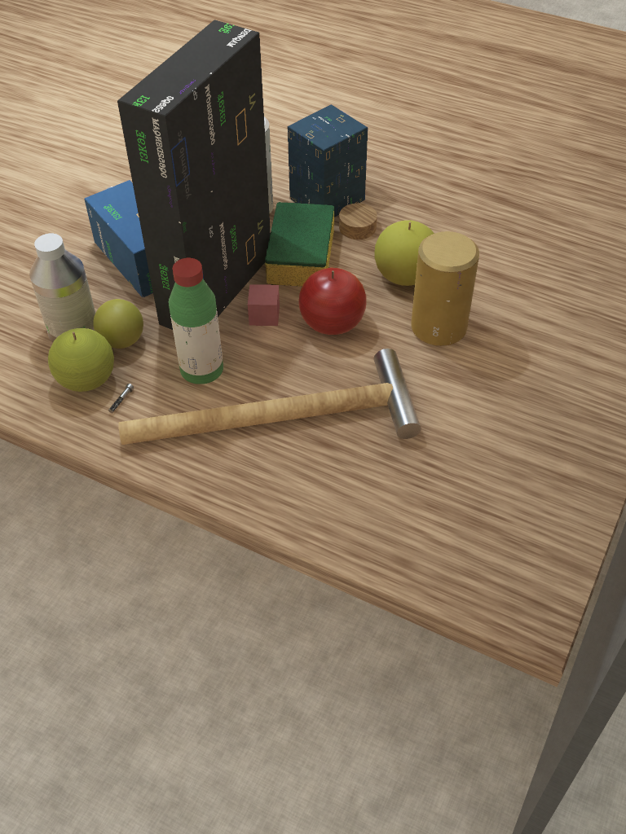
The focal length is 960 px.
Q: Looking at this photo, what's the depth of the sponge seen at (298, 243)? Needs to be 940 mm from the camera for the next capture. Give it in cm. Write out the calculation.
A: Real span ≈ 7.6 cm
Opposite edges: (269, 241), (330, 247)
Span in pixels = √((330 − 269)² + (247 − 241)²) = 61 px
Depth = focal length × real span ÷ span in pixels = 960 × 7.6 ÷ 61 = 119.6 cm
